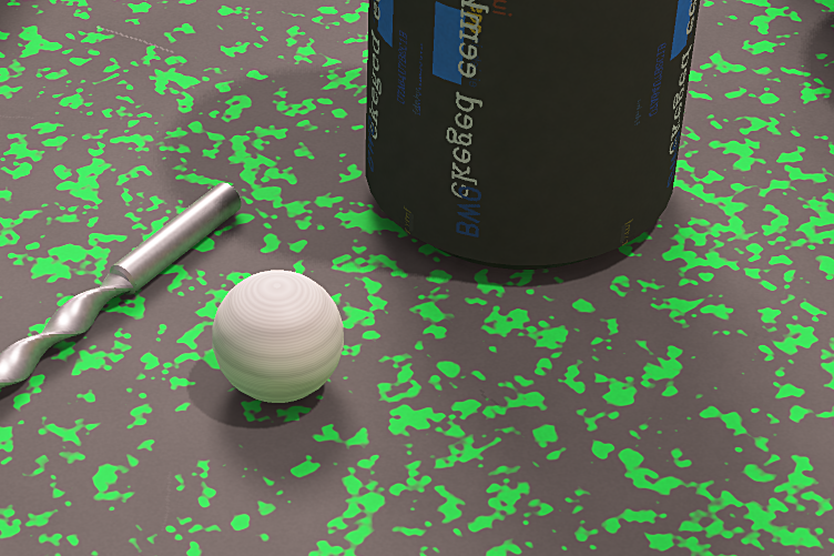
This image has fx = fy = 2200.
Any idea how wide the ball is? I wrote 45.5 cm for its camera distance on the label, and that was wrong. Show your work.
Distance ~ 41.9 cm
Edge pixels: (212, 336), (343, 336)
Span in pixels = 343 - 212 = 131 px
Real span = distance * span in pixels / focal length = 41.9 * 131 / 2200 = 2.5 cm
